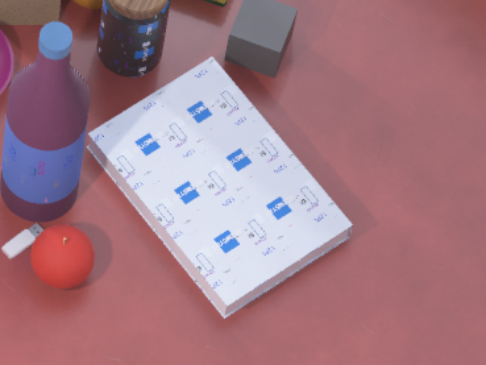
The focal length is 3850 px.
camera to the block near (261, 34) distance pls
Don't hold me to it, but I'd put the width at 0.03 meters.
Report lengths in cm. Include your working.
Real size ≈ 5.5 cm
Opposite edges: (234, 24), (287, 44)
Size in pixels = √((287 − 234)² + (44 − 24)²) = 57 px
Distance from the camera = focal length × real size ÷ size in pixels = 3850 × 5.5 ÷ 57 = 371.5 cm
